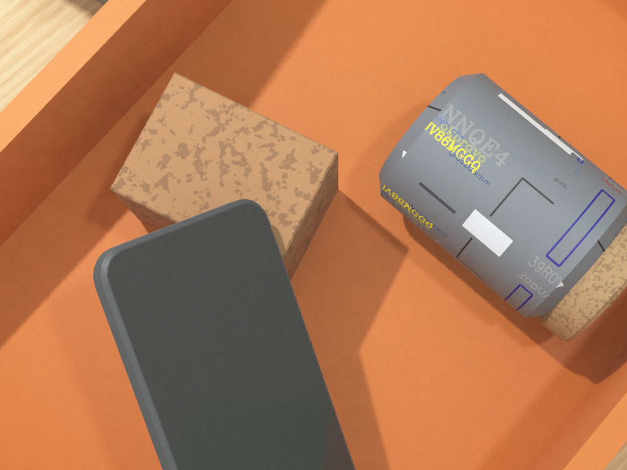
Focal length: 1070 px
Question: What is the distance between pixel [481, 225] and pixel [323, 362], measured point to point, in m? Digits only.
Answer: 0.099

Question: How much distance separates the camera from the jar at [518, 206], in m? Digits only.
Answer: 0.41

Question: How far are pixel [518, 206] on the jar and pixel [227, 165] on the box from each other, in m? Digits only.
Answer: 0.114

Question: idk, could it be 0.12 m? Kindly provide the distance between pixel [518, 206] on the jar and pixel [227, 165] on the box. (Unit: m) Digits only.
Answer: 0.114

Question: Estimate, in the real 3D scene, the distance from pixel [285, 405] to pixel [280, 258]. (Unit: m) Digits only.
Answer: 0.055

